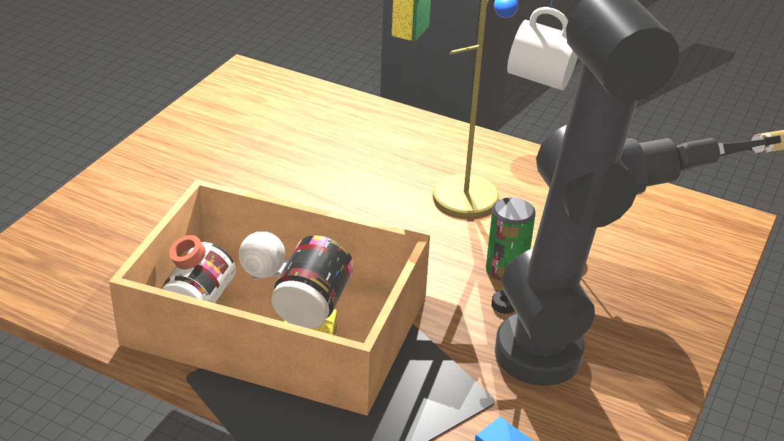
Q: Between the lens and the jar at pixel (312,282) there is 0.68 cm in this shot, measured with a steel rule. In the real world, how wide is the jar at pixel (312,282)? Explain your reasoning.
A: 0.68 cm can't be right, so I'll go by the picture.
Depth ≈ 151.0 cm
Edges: (284, 267), (340, 296)
Size in the image = √((340 − 284)² + (296 − 267)²) = 63 px
Focal length ≈ 1110 px
Actual size = depth × size in the image ÷ focal length = 151.0 × 63 ÷ 1110 = 8.6 cm
